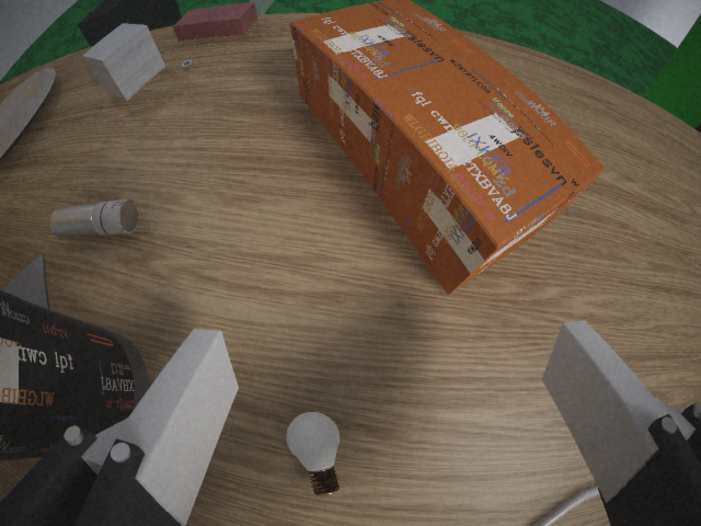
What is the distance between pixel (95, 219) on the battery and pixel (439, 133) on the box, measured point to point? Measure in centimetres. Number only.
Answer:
19.3
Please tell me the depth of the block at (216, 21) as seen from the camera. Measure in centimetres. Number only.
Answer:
23
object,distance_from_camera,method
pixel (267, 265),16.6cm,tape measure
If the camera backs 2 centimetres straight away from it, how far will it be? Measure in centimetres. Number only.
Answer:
18.6
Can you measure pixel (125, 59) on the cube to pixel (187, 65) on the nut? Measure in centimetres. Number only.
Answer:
5.8
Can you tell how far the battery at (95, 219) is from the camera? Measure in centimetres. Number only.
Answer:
15.5
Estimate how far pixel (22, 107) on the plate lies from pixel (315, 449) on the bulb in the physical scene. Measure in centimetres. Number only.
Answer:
50.7
